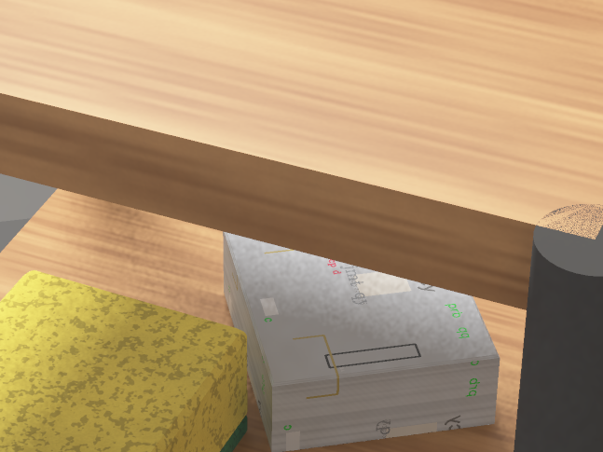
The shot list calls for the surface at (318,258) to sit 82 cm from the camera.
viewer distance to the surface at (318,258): 69.3 cm.
